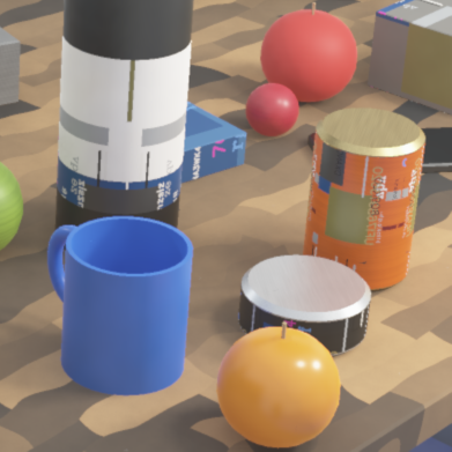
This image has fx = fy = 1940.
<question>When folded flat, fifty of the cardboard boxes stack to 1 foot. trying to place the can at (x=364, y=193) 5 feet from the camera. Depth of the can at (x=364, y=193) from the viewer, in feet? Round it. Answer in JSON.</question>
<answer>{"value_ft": 4}</answer>
